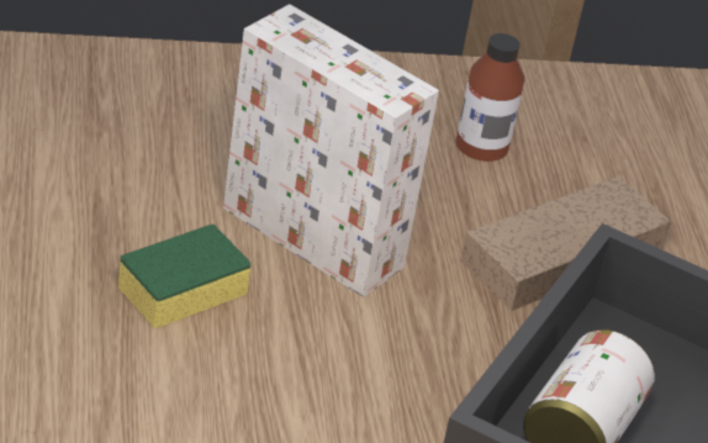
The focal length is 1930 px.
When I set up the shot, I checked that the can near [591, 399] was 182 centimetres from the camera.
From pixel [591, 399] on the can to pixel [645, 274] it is 24 centimetres.
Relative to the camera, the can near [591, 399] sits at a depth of 182 centimetres.
